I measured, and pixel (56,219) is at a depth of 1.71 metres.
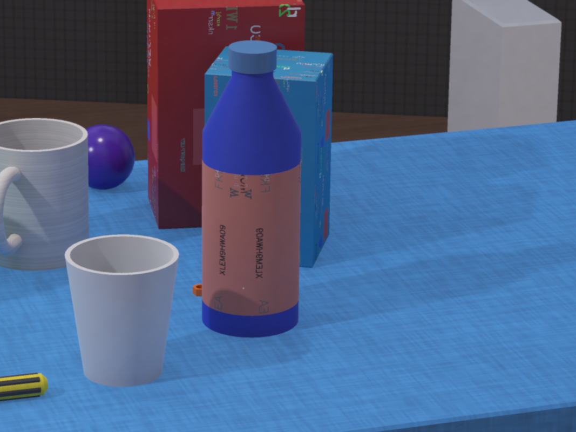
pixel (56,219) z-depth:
1.71 metres.
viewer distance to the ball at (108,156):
1.85 metres.
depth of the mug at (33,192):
1.7 metres.
